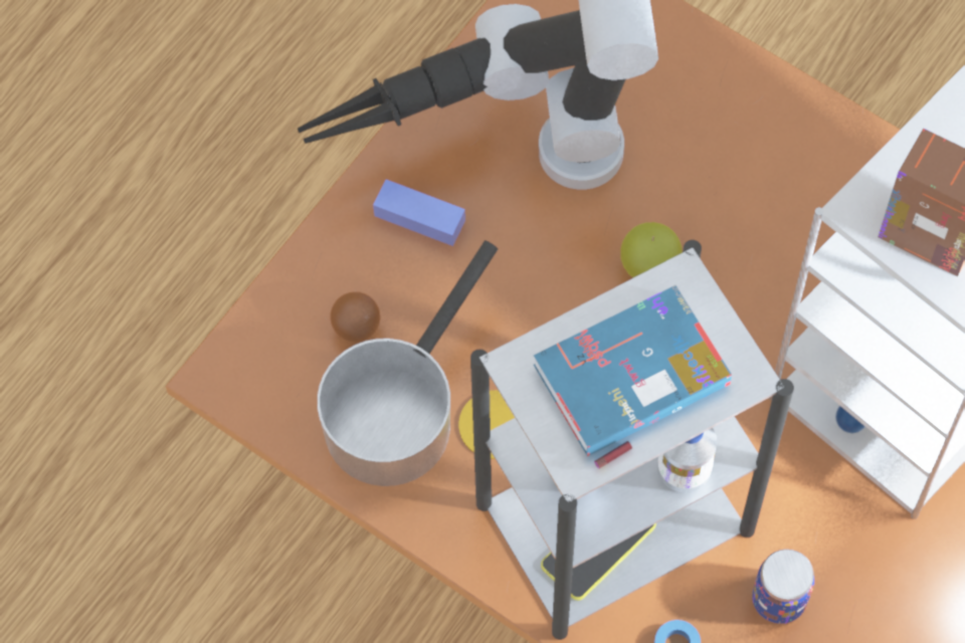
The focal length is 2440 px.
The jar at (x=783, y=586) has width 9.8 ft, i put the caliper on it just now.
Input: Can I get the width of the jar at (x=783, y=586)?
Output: I think there's been a mix-up: it looks like 0.2 ft, not 9.8 ft.
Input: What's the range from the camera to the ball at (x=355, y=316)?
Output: 10.5 ft
